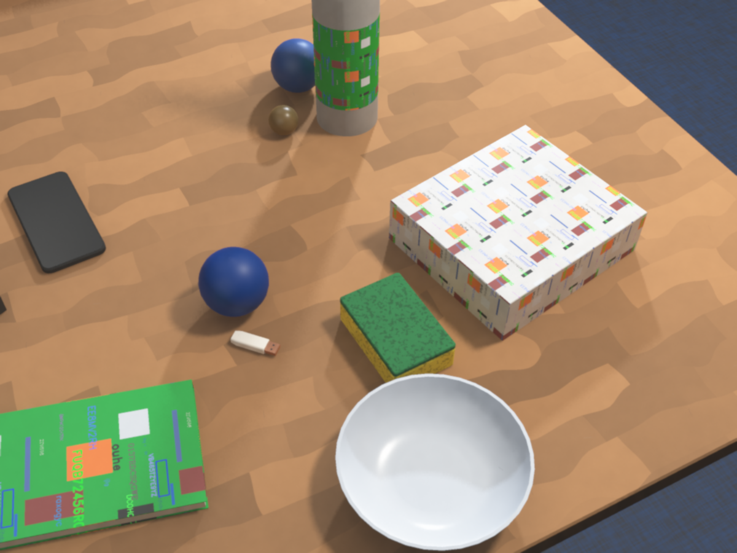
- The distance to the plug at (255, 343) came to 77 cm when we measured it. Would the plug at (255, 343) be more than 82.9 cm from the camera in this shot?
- no
